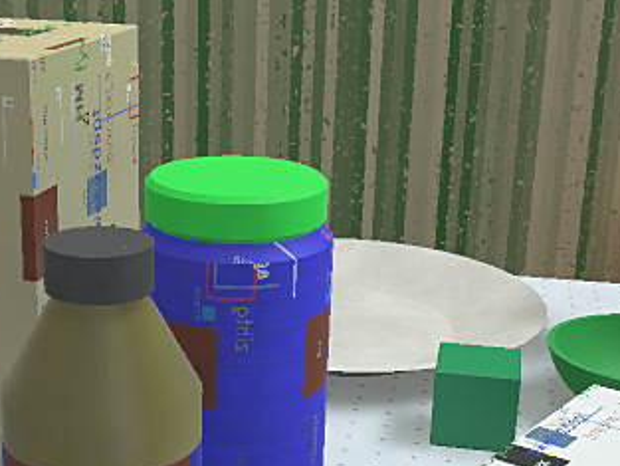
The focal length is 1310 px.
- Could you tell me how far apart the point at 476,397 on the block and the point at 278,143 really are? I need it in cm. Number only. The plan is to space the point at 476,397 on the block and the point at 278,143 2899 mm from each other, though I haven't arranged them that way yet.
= 249.5
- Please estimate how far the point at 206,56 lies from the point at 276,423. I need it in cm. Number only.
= 255.3
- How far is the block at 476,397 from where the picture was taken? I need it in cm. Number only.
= 54.8
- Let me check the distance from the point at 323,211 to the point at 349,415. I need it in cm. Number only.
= 18.7
